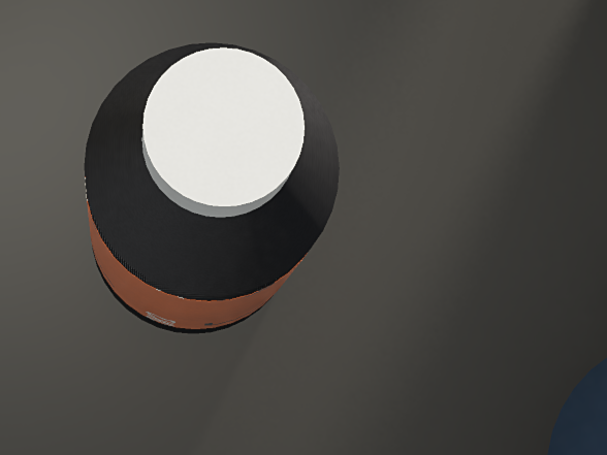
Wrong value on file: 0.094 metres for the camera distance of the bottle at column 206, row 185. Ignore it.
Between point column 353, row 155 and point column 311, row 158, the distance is 0.114 metres.
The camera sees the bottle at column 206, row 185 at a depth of 0.325 metres.
